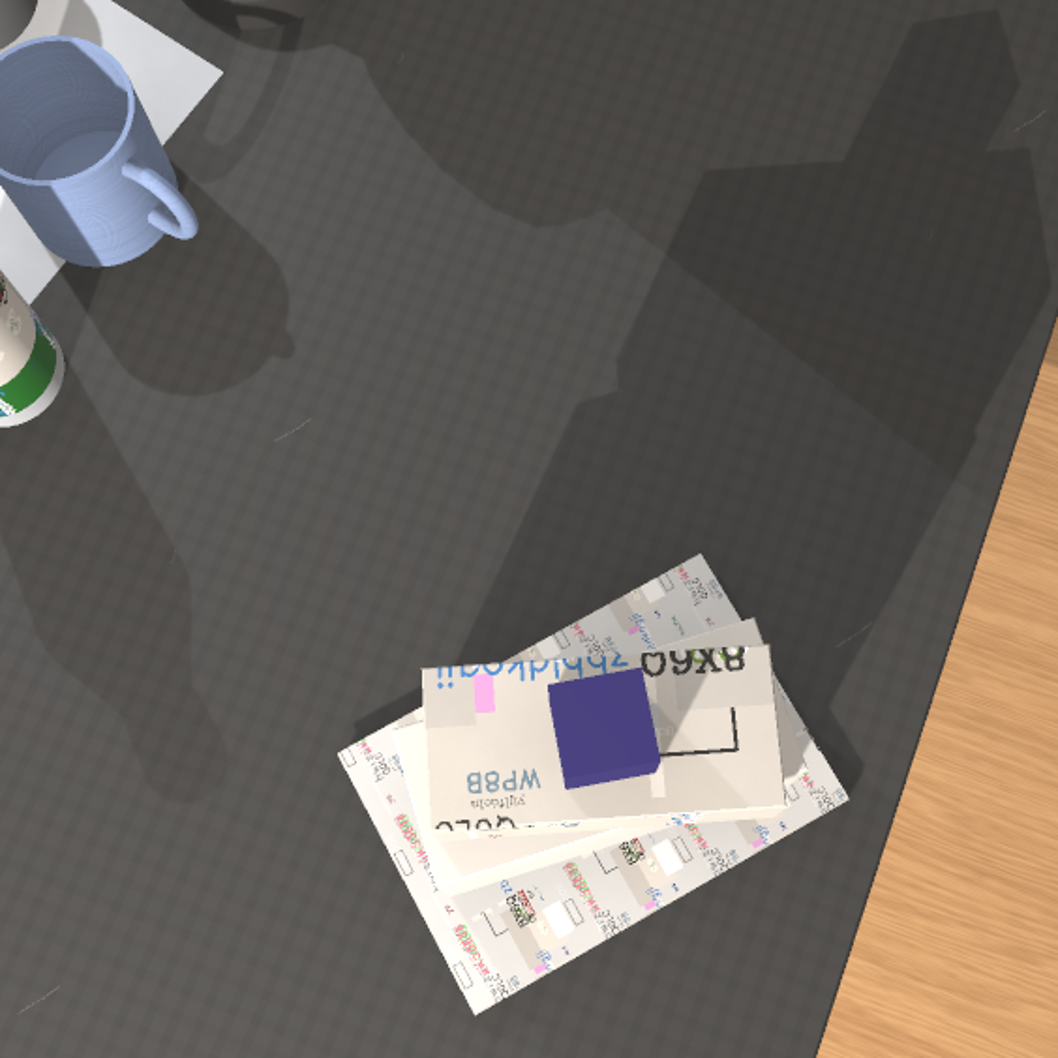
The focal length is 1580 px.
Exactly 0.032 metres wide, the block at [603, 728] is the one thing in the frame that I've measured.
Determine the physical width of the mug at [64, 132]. around 0.065 metres
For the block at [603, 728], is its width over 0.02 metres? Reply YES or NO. YES
